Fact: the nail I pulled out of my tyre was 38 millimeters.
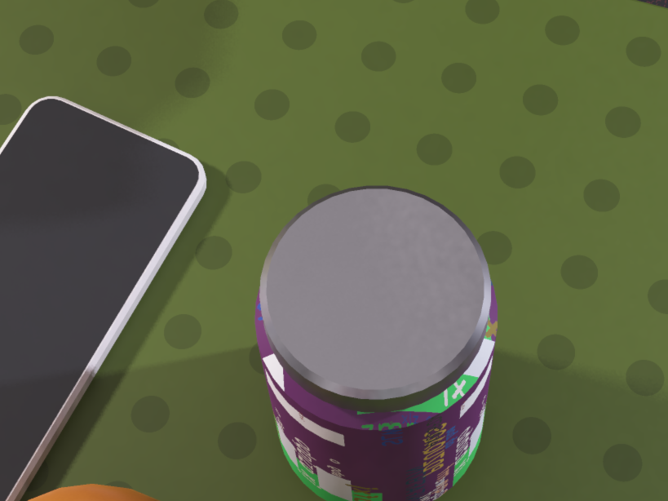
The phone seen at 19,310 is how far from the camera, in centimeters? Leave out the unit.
56
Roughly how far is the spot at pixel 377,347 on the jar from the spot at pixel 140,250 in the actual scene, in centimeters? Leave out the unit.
15.6
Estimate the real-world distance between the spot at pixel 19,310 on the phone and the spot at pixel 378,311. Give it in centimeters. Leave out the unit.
17
